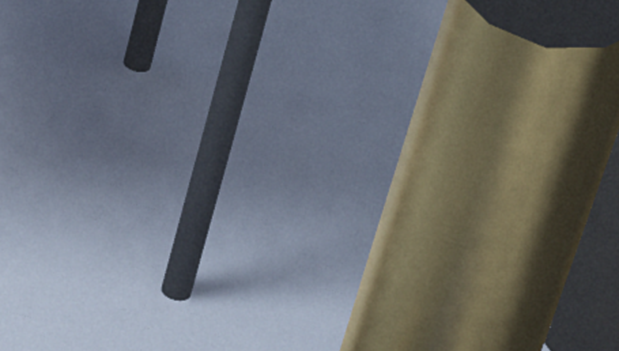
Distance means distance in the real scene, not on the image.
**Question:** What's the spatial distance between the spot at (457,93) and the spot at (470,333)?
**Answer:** Approximately 9.3 cm

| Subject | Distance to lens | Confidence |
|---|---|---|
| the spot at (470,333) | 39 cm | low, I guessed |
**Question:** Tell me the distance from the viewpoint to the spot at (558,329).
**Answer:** Approximately 144.2 cm

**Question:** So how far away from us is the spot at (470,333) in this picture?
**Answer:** Approximately 123 cm

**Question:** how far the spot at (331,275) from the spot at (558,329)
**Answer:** Approximately 181.8 cm

